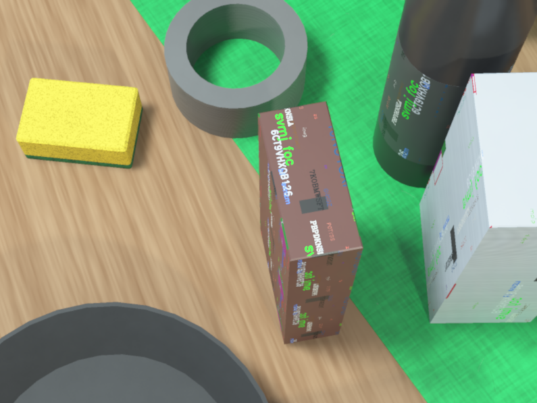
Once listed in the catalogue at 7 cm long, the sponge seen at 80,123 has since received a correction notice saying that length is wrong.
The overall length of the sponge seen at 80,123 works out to 9.1 cm.
